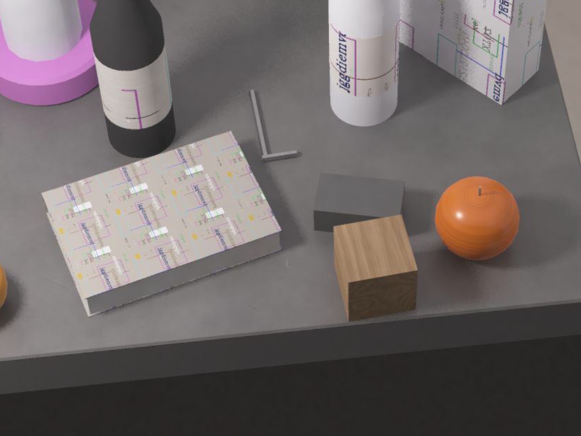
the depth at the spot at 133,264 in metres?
about 1.45 m
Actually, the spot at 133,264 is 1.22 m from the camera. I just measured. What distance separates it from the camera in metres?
1.22 m
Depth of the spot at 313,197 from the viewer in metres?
about 1.28 m
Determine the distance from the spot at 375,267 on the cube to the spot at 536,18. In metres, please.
about 0.24 m
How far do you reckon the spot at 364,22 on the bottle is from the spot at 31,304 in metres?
about 0.3 m
